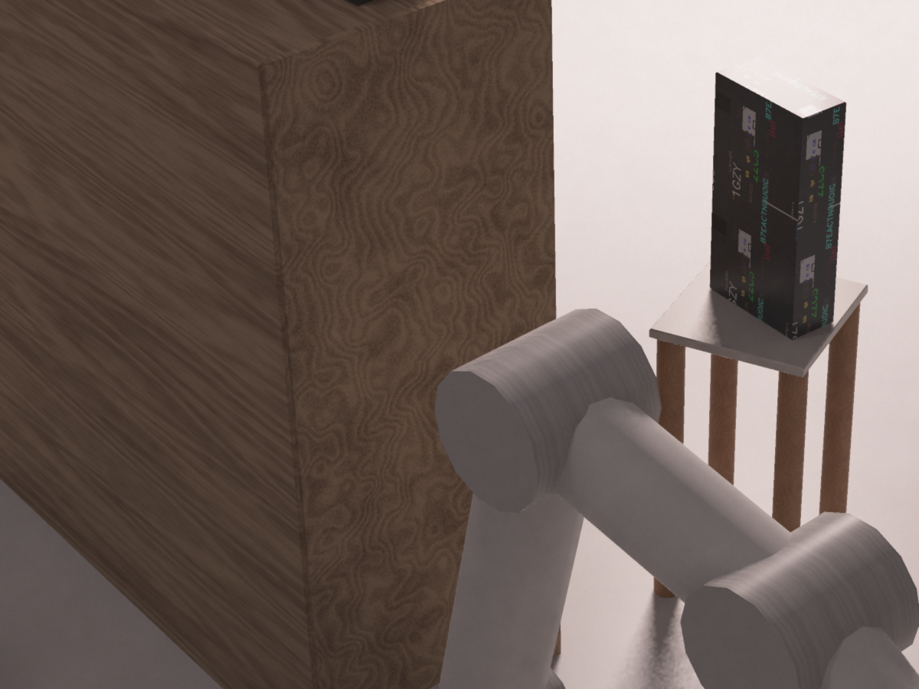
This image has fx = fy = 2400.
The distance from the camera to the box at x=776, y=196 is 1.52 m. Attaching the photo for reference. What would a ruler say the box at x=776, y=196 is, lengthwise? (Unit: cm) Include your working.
Depth ≈ 152.0 cm (as stated)
Opposite edges: (771, 326), (781, 69)
Size in the image = √((781 − 771)² + (326 − 69)²) = 257 px
Real size = depth × size in the image ÷ focal length = 152.0 × 257 ÷ 2400 = 16.3 cm
